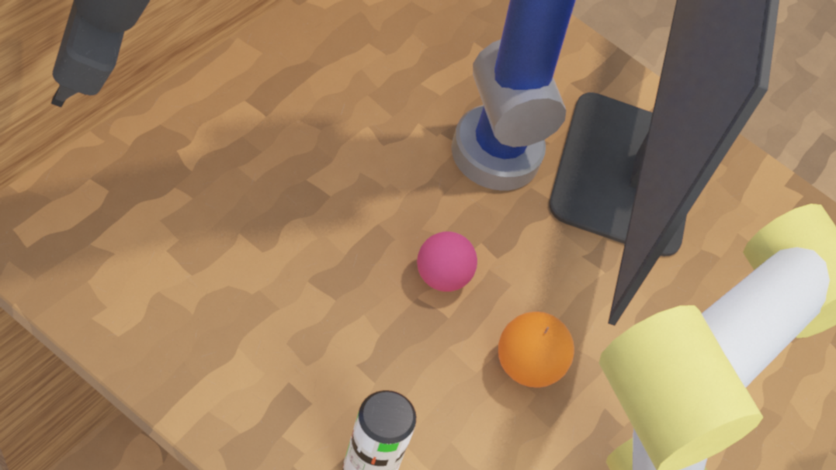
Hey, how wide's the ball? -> 6.5 cm
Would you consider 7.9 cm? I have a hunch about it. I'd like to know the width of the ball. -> 6.5 cm
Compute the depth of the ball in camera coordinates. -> 116.9 cm
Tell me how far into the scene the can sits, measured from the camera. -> 96.6 cm
